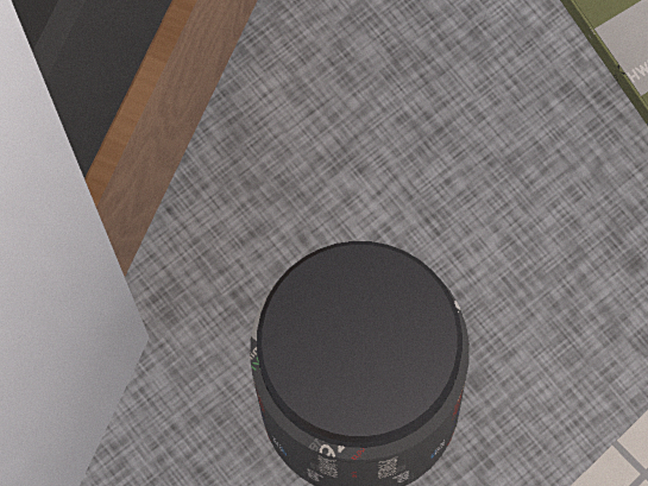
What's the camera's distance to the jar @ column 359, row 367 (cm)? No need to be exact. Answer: 88
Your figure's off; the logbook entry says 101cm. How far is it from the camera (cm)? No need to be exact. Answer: 101
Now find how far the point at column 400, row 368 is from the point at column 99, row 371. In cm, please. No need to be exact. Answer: 14
